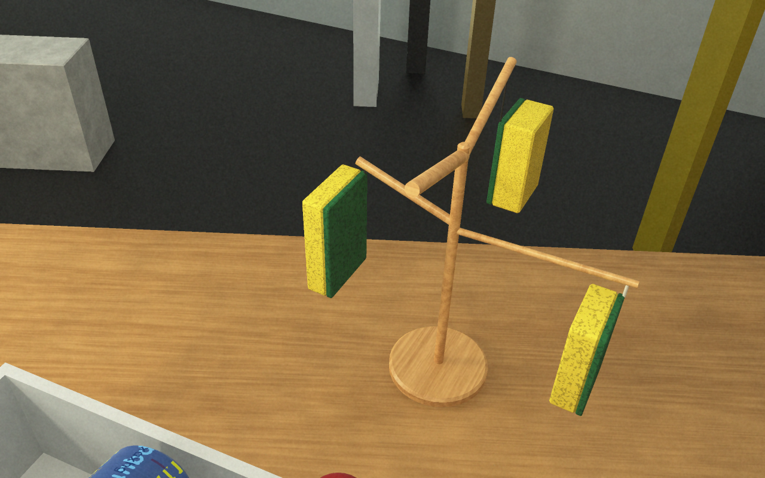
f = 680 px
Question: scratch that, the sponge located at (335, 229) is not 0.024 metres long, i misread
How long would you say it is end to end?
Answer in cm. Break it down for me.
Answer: Depth ≈ 66.2 cm
Endpoints: (333, 296), (335, 171)
Size in pixels = √((335 - 333)² + (296 - 171)²) = 125 px
Actual size = depth × size in pixels / focal length = 66.2 × 125 / 680 = 12.2 cm
